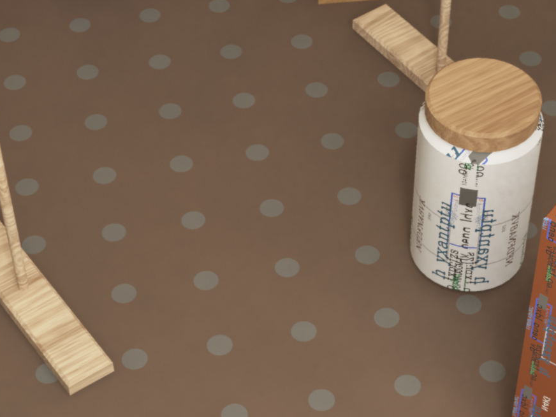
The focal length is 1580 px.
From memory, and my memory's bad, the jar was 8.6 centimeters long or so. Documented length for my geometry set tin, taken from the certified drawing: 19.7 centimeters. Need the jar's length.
Around 14.6 centimeters, longest side.
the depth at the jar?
I'd estimate 88.5 centimeters.
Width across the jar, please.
6.9 centimeters
